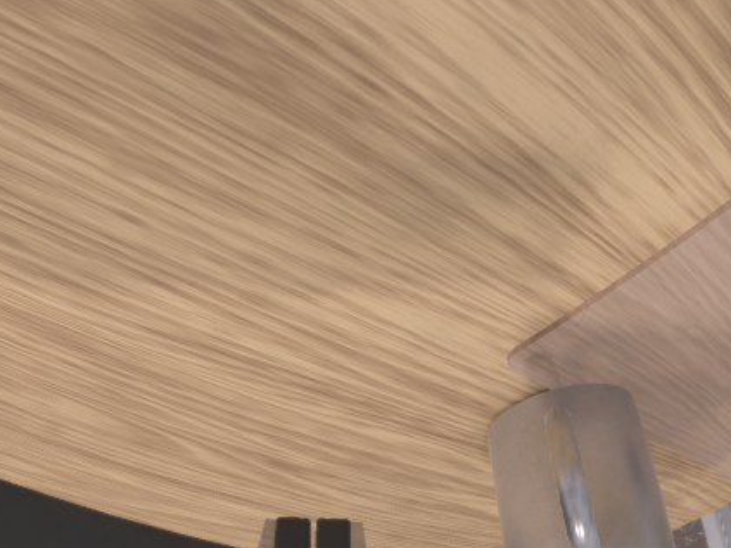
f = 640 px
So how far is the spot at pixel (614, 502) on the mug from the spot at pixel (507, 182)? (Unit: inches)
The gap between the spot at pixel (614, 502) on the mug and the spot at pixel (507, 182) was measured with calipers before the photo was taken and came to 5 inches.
5 inches
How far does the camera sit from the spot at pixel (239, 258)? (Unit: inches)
7 inches
